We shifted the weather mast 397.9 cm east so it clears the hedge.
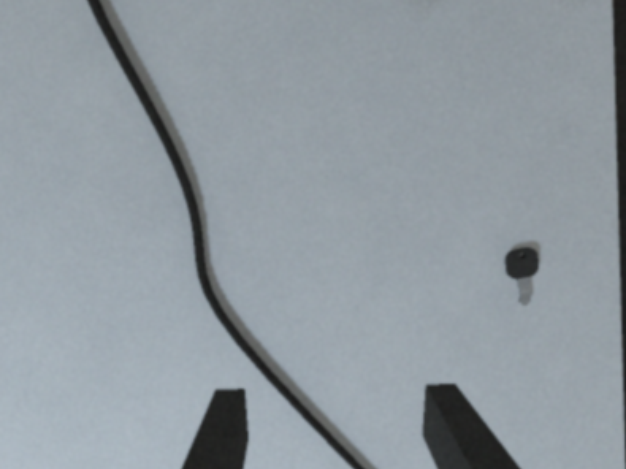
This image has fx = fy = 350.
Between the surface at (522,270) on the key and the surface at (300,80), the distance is 18.3 cm.
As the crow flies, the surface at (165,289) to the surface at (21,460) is 18.1 cm.
